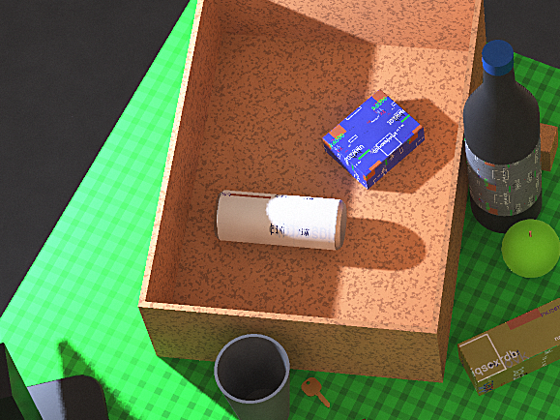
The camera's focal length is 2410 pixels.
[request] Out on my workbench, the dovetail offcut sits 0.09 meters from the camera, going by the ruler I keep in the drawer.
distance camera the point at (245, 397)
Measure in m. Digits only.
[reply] 2.47
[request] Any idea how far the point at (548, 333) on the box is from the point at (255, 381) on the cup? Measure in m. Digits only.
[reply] 0.3
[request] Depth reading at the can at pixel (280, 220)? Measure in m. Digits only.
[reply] 2.51
